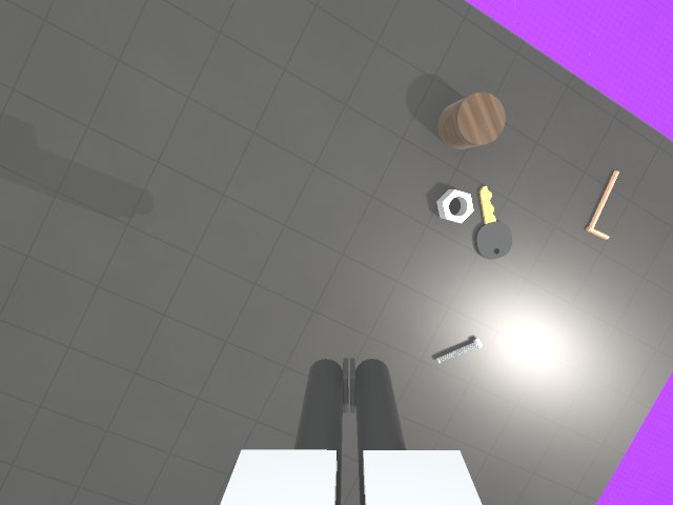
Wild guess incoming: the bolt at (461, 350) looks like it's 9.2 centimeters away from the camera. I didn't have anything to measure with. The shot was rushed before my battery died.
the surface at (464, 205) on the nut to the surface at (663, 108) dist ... 139.8 centimeters
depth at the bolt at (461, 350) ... 29.5 centimeters
